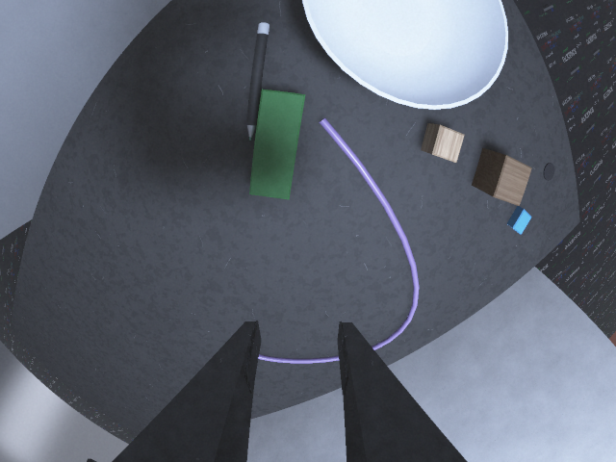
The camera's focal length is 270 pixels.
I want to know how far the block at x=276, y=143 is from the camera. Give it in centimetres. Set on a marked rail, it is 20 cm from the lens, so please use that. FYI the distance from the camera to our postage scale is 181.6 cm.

20 cm

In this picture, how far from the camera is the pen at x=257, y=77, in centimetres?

approximately 19 cm

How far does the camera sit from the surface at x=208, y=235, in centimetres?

approximately 25.8 cm

